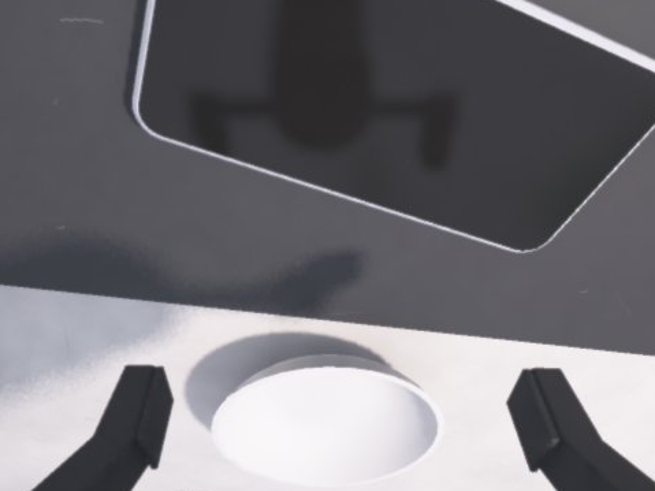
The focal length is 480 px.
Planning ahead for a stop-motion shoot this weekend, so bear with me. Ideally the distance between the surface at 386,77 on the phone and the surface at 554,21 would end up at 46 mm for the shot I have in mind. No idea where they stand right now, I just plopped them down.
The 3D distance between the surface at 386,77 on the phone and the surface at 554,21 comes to 45 mm.
